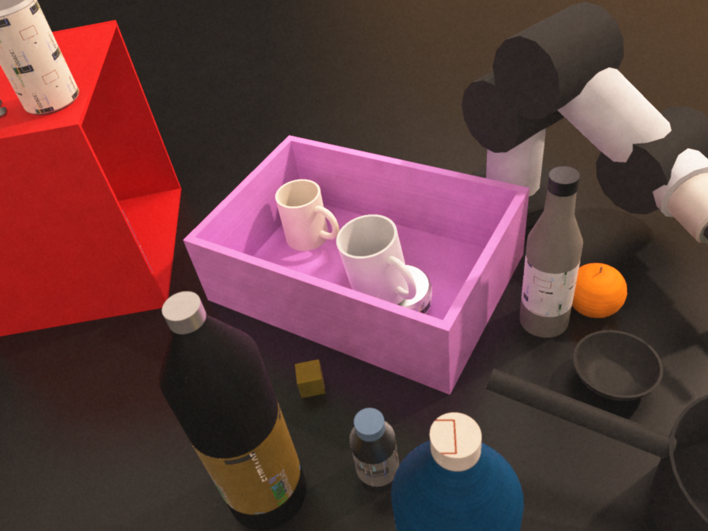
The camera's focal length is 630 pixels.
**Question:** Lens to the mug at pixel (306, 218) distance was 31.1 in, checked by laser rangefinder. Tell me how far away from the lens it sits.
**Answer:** 31.1 in

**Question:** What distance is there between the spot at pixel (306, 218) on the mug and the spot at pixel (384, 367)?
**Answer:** roughly 8.8 in

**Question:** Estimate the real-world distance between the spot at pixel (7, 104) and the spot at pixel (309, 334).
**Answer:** roughly 16 in

